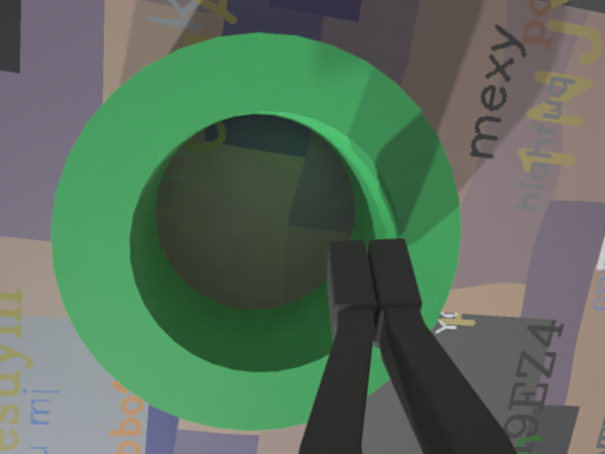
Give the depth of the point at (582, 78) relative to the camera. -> 18.7 centimeters
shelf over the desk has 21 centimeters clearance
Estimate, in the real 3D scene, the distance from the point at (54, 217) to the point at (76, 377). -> 8.8 centimeters
